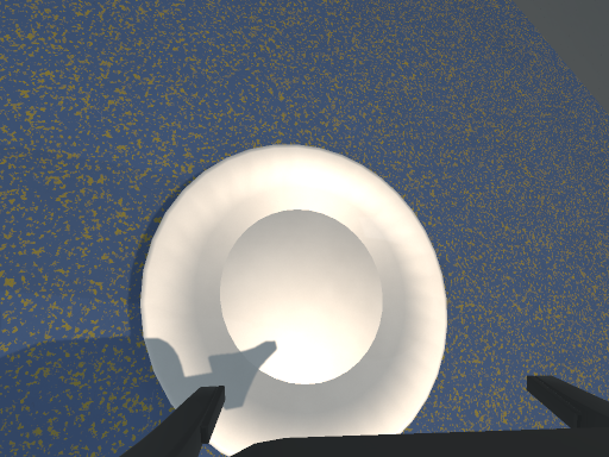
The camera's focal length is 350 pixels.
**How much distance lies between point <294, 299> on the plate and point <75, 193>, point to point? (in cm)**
17 cm.

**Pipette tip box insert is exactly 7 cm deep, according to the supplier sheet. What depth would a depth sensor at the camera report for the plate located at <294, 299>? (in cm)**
26 cm.

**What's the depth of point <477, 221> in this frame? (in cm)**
36 cm.

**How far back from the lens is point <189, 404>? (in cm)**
11 cm.

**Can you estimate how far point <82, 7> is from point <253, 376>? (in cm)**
31 cm.

